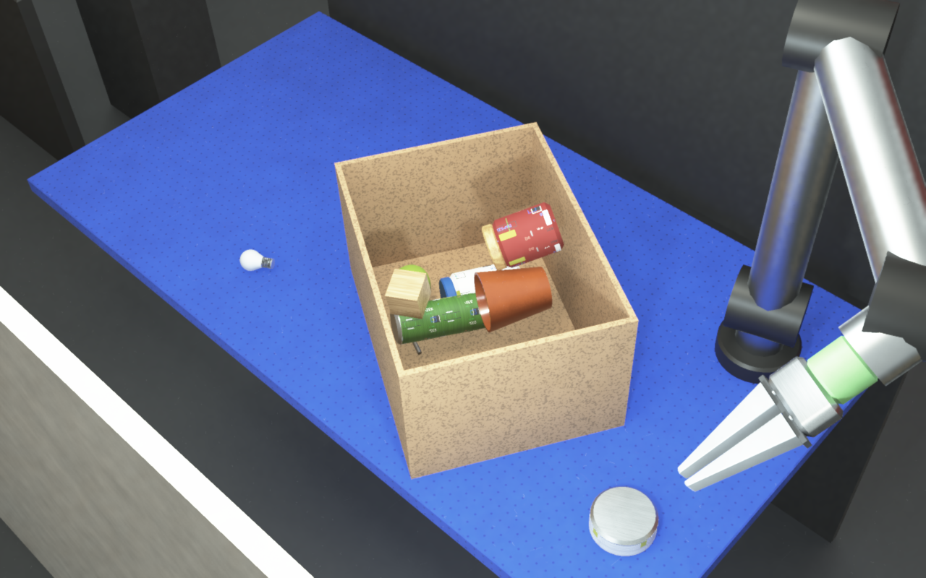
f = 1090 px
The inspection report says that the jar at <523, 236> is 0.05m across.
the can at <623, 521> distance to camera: 1.02m
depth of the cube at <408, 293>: 1.1m
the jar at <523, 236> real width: 0.05m
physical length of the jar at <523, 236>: 0.07m
